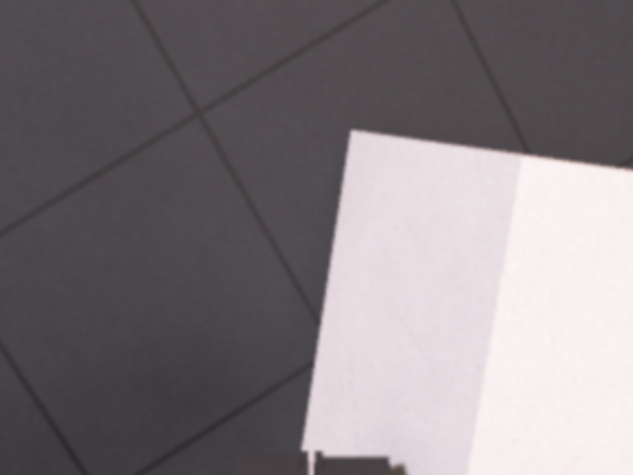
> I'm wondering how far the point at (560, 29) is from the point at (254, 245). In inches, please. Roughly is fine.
Straight line: 2 inches.
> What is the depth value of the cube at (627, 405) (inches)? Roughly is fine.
The camera is 5 inches from the cube at (627, 405).
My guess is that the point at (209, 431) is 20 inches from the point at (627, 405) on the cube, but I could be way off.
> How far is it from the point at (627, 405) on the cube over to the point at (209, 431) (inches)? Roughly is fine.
Just about 3 inches.
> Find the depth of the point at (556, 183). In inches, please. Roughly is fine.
Approximately 5 inches.
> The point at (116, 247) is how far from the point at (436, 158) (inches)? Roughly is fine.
It's about 2 inches.
